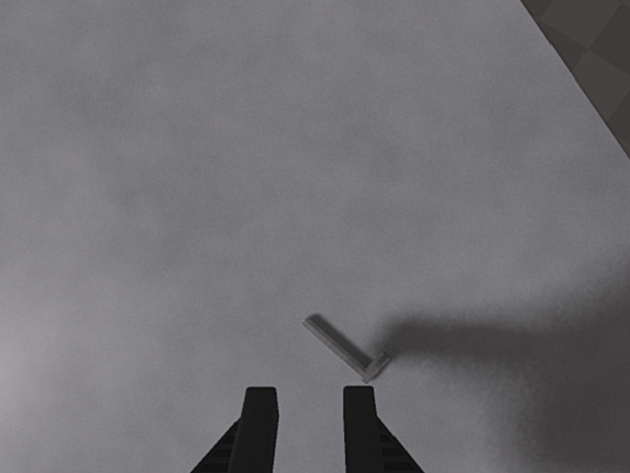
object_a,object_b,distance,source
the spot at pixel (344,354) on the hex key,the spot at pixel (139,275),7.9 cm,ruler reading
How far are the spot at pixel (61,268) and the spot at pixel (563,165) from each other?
Approximately 18 cm.

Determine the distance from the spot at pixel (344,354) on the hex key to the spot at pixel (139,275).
7.9 cm.

